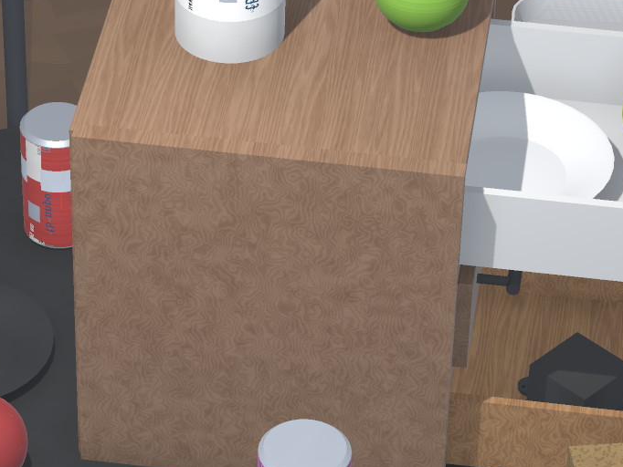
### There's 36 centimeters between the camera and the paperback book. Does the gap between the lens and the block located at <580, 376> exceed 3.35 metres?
No.

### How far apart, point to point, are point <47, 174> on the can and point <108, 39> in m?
approx 0.3 metres

